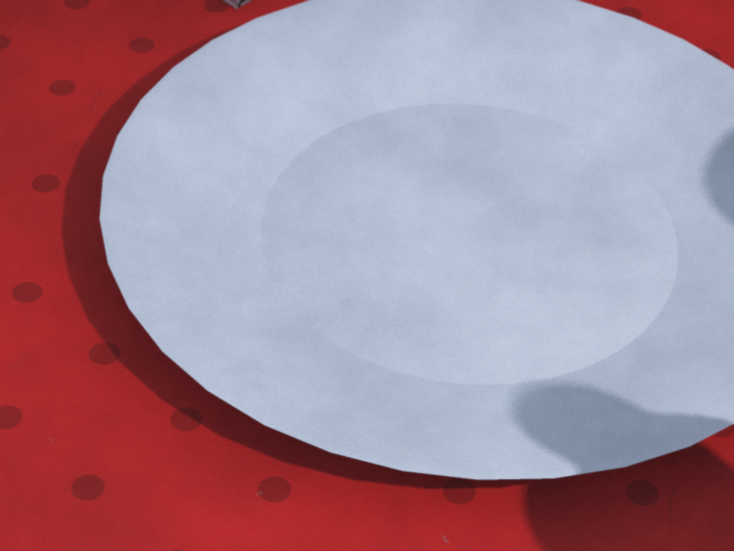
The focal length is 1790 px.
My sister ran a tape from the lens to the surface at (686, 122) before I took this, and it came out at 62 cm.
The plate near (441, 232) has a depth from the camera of 58.6 cm.
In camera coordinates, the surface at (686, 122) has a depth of 62 cm.
